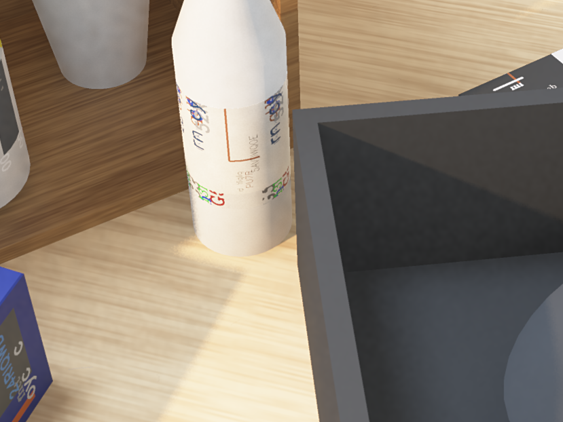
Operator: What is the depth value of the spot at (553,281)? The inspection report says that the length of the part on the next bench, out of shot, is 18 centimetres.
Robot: 70.6 centimetres or so.
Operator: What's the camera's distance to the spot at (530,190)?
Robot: 68.2 centimetres from the camera.
